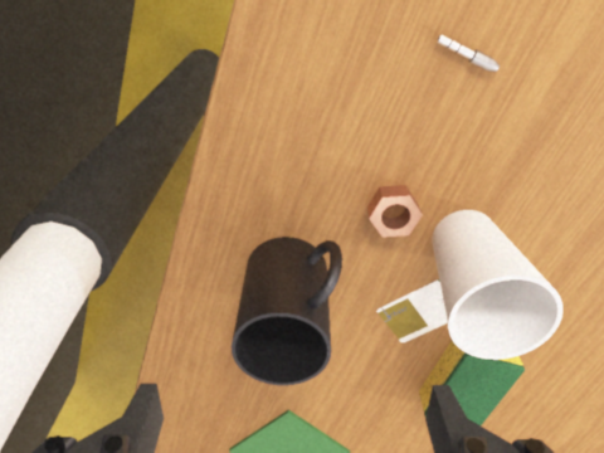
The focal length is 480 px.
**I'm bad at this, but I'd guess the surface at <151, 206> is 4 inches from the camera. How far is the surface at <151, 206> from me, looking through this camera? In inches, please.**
Roughly 47.4 inches.

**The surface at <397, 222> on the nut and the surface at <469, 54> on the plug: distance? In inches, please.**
Roughly 5.7 inches.

